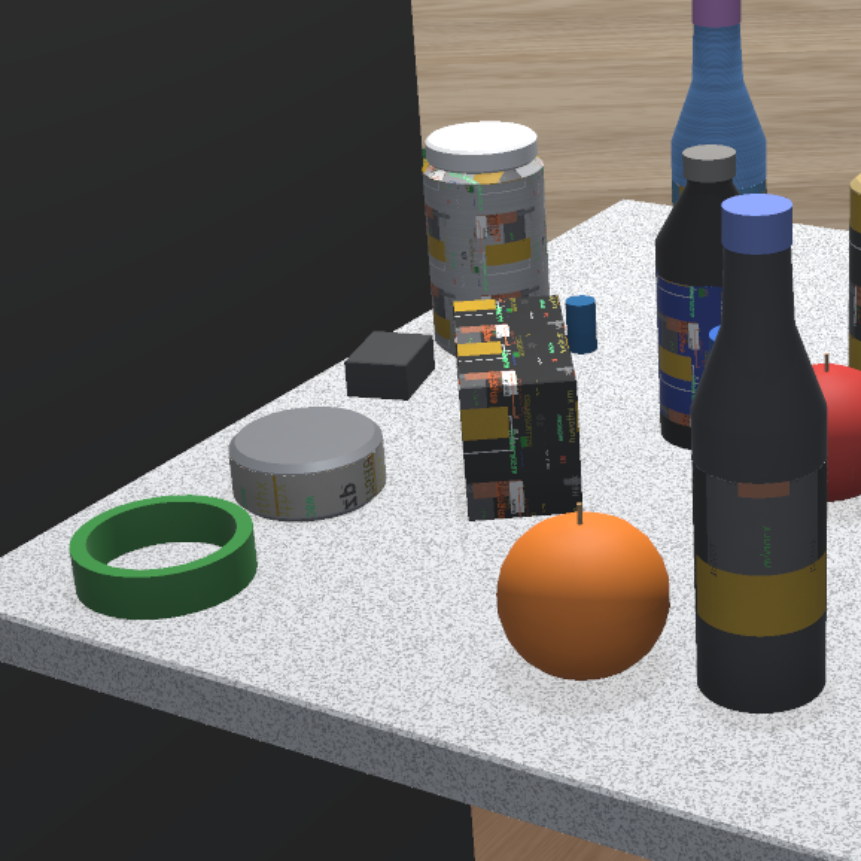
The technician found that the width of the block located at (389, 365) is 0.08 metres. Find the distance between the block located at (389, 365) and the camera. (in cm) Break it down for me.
Real span = 8.0 cm (as stated)
Edges: (344, 363), (434, 368)
Apparent span = sqrt((434 - 344)**2 + (368 - 363)**2) = 90 px
Focal length ~ 2030 px
Distance = focal length * real span / apparent span = 2030 * 8.0 / 90 = 180.4 cm
